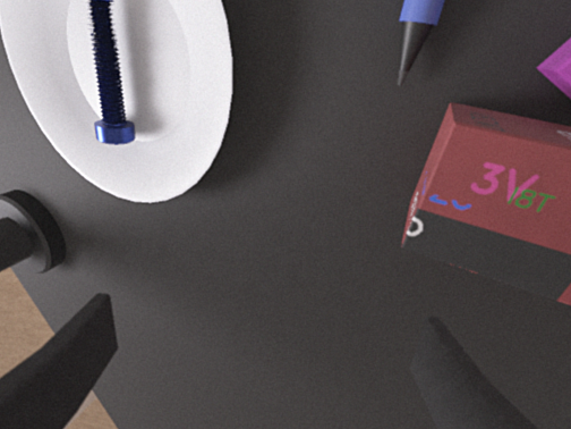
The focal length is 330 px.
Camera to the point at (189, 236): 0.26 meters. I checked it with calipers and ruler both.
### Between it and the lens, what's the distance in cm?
26 centimetres

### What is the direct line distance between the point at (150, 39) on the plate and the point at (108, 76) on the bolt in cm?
Approx. 3.5 centimetres

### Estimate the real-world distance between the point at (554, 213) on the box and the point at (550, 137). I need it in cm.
Approx. 2.5 centimetres

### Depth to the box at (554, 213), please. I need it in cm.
Approx. 11.3 centimetres

